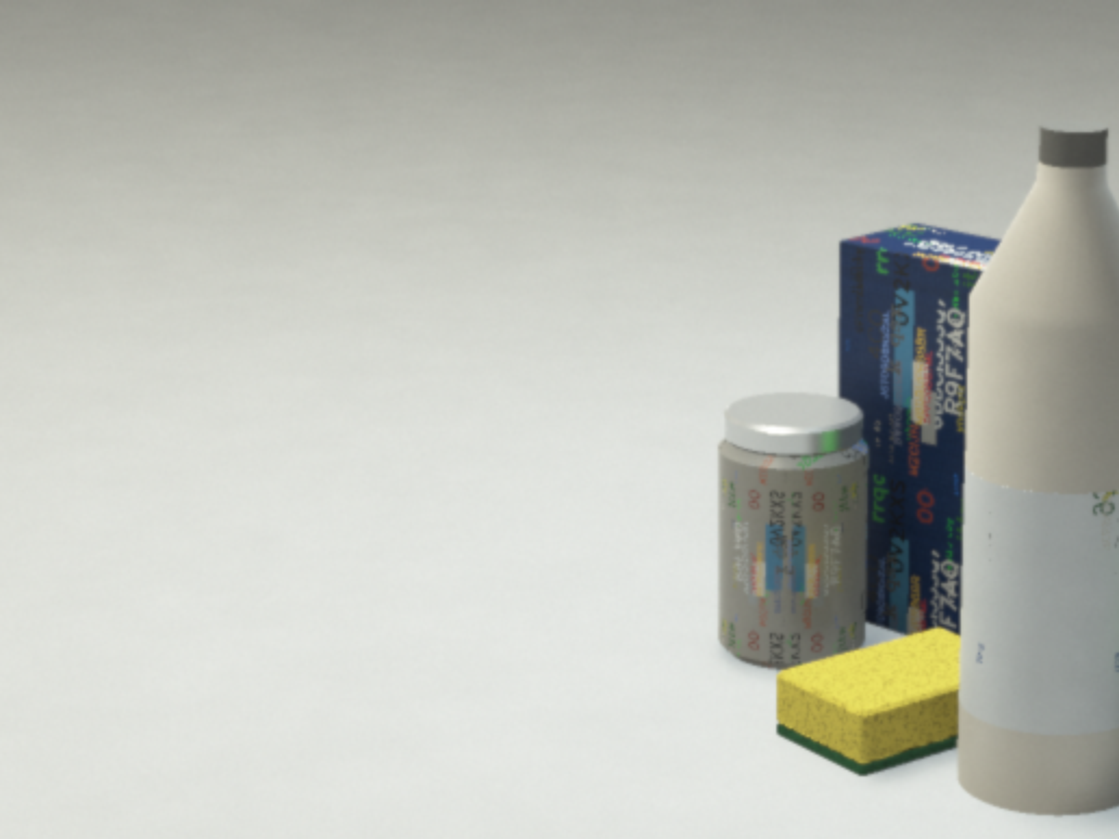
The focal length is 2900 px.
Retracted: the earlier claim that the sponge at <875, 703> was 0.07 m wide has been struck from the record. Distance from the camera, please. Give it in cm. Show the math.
Actual span: about 9.0 cm
Opposite edges: (782, 734), (957, 686)
Span in the image = sqrt((957 - 782)^2 + (734 - 686)^2) = 181 px
Depth = focal length * actual span / span in the image = 2900 * 9.0 / 181 = 144.2 cm
